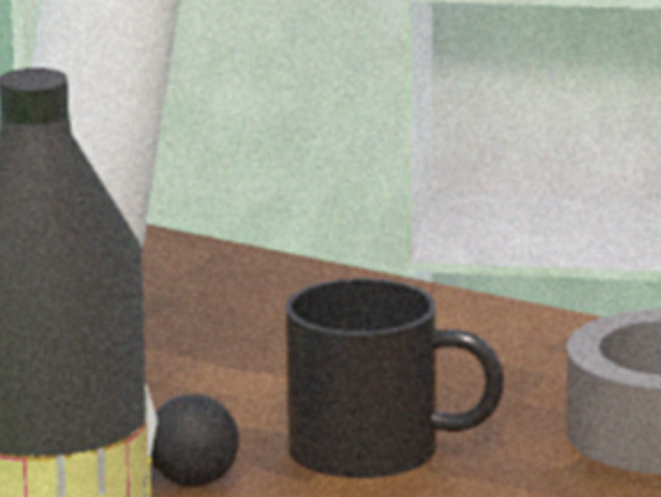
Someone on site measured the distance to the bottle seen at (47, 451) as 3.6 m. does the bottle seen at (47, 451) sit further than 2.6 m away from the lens Yes.
